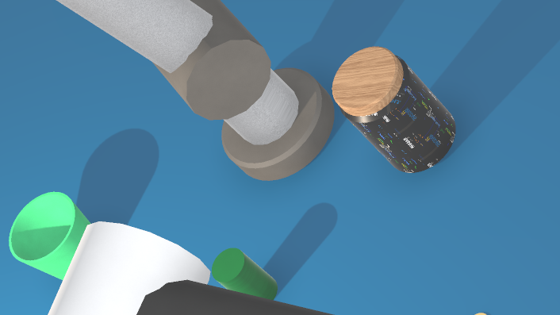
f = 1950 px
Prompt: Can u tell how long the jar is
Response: 0.14m

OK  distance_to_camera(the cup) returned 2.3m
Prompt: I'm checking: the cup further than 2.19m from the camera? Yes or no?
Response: yes

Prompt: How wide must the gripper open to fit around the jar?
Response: 0.08m

